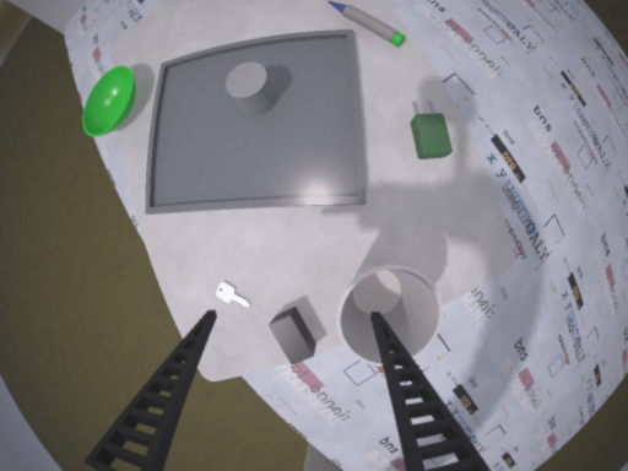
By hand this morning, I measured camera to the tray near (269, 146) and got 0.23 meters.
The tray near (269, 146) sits 0.23 meters from the camera.
